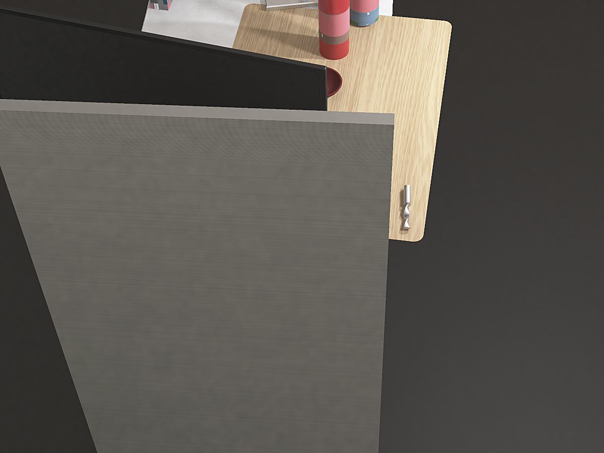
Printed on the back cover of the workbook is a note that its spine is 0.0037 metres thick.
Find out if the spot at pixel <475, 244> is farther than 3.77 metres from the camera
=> No
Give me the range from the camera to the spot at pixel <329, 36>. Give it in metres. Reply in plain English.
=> In camera coordinates, the spot at pixel <329, 36> has a depth of 2.24 metres.
